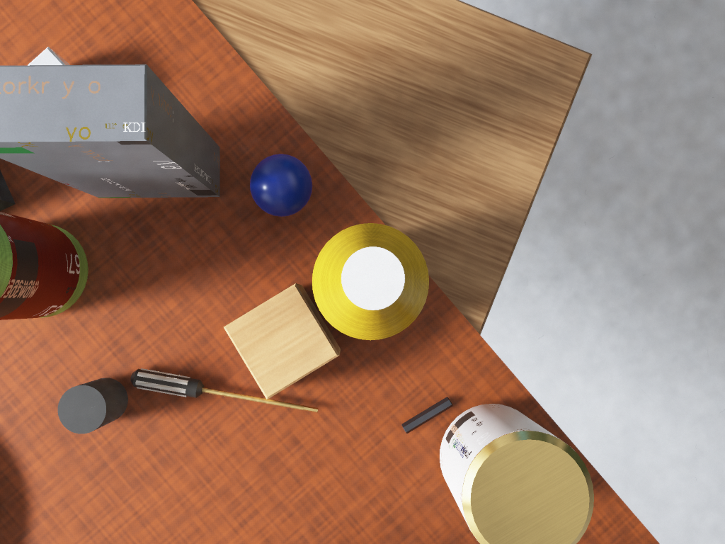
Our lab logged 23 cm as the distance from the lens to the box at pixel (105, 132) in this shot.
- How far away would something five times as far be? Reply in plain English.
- It works out to 115 cm.
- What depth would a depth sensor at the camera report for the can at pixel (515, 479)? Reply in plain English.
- In camera coordinates, the can at pixel (515, 479) has a depth of 27.3 cm.
